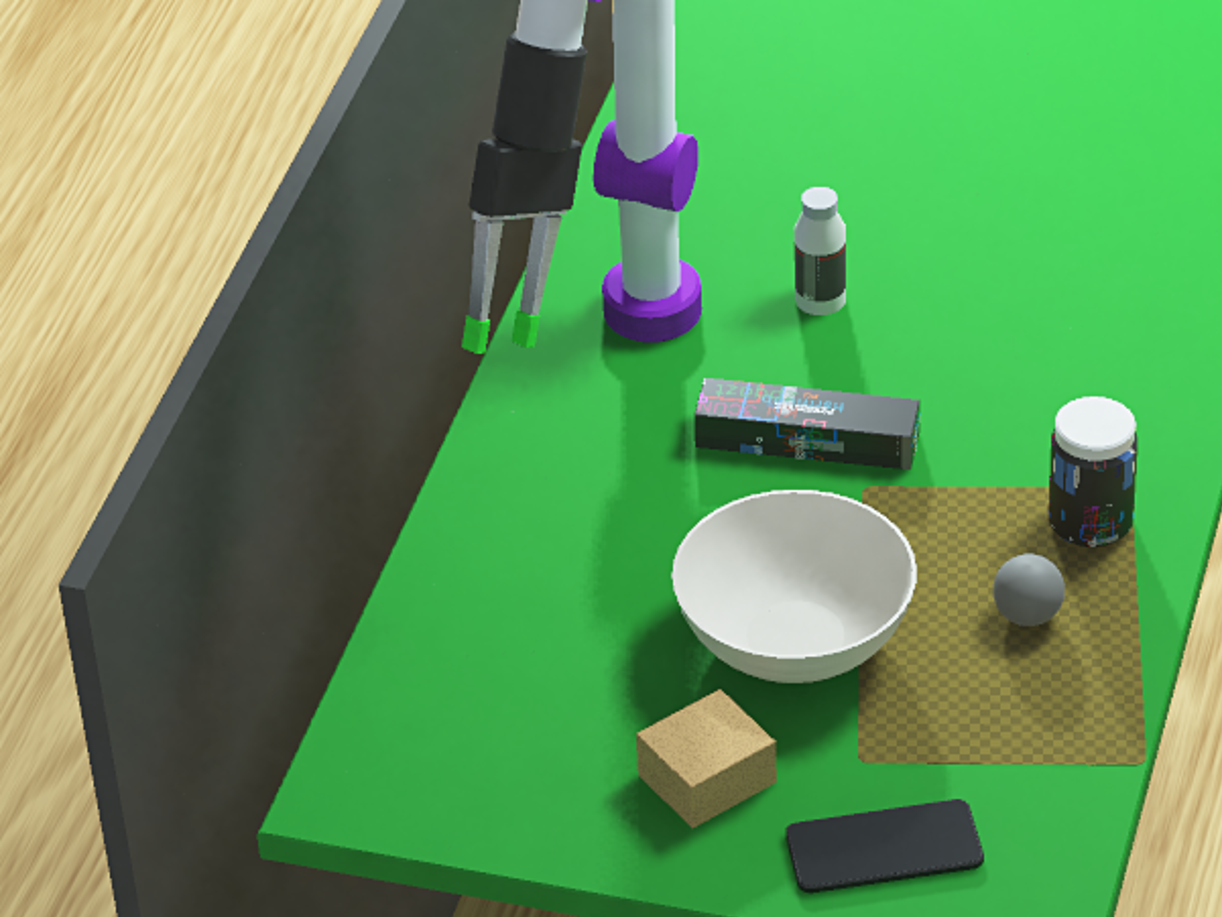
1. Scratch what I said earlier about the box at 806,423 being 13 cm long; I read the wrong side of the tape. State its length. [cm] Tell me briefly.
Maybe 18 cm.
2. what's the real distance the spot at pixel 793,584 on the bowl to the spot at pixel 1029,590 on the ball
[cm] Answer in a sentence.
I'd say 20 cm.
